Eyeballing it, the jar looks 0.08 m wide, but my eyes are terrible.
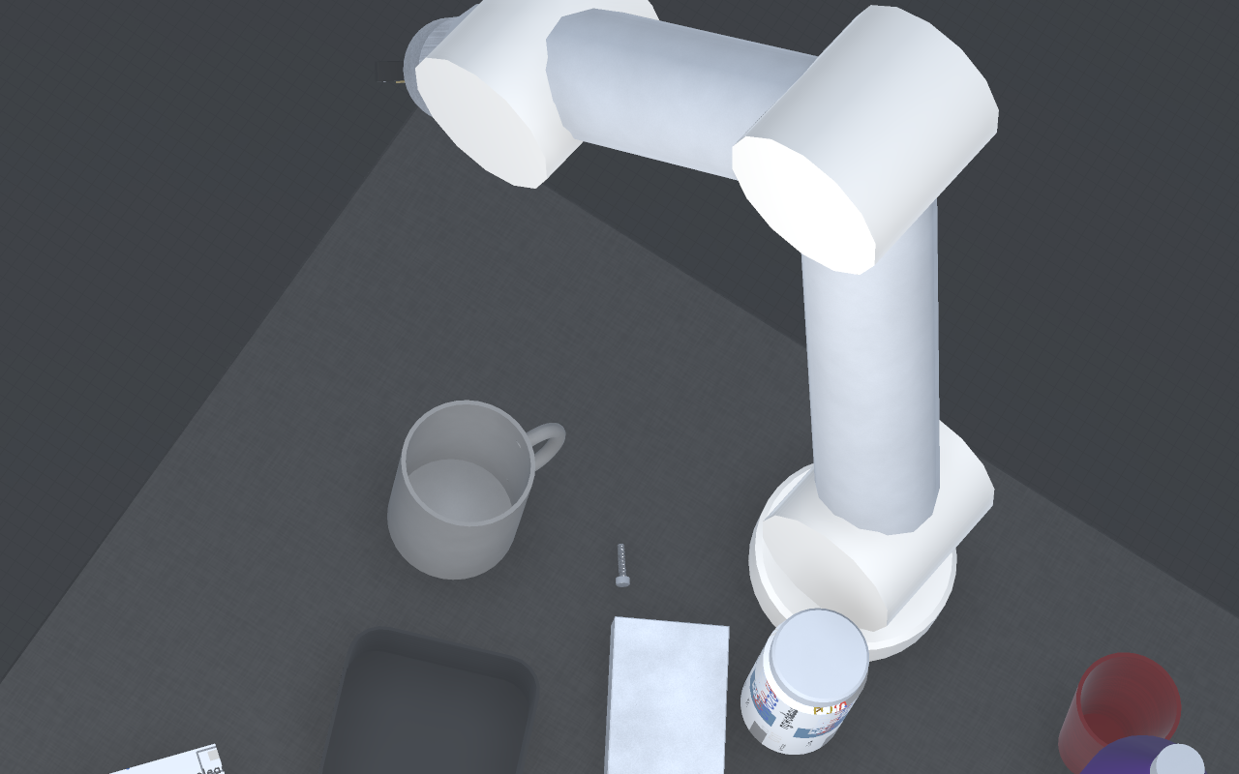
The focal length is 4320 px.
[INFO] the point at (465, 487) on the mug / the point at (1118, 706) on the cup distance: 0.47 m
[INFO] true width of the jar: 0.07 m
